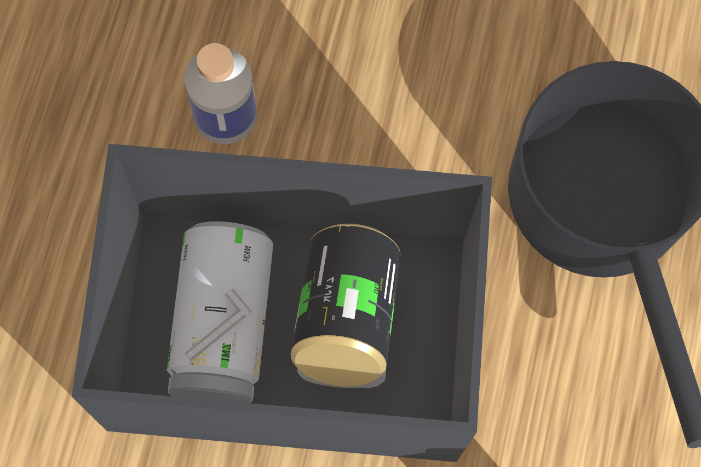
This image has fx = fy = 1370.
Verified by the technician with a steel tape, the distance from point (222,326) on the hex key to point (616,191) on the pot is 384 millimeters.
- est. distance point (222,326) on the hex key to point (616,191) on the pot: 384 millimeters
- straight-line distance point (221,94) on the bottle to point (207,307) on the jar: 182 millimeters
